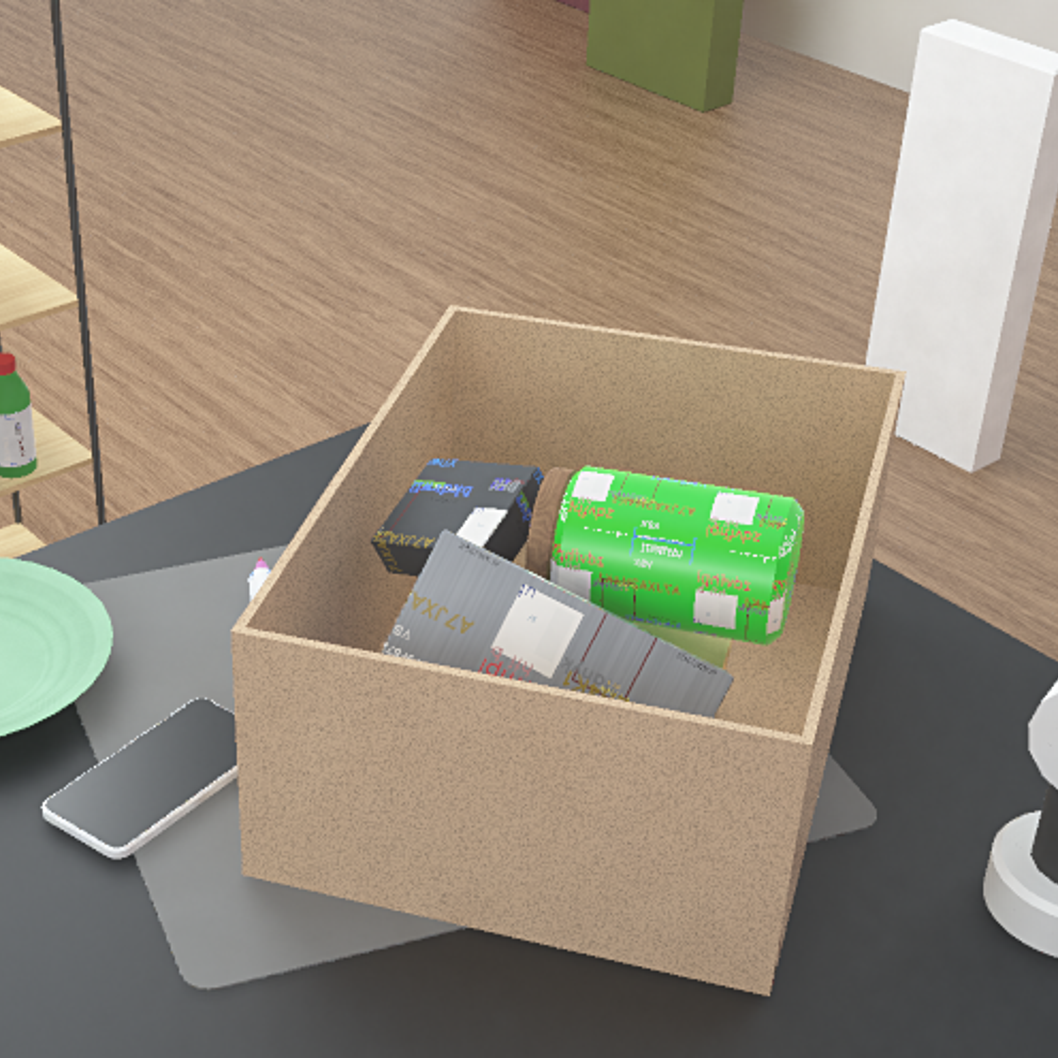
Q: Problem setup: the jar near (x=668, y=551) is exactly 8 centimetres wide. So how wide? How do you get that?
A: True span = 8.0 cm (as stated)
So the width is 8.0 cm.
